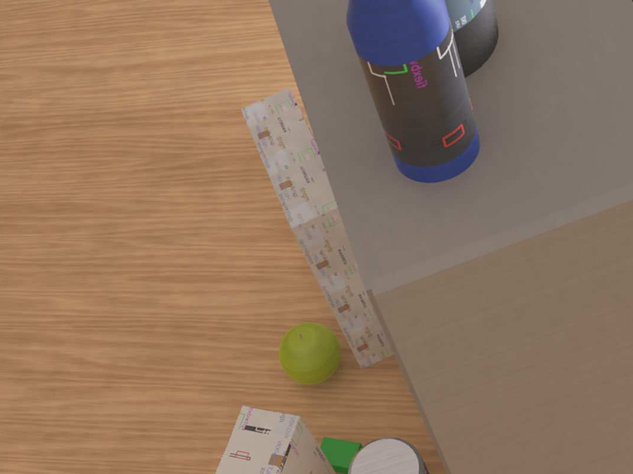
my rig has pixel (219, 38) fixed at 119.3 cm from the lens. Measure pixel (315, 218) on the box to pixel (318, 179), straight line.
approximately 3.4 cm
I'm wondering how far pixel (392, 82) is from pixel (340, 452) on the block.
approximately 46.1 cm
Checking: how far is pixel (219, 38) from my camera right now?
119.3 cm
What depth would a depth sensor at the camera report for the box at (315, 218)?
approximately 73.3 cm
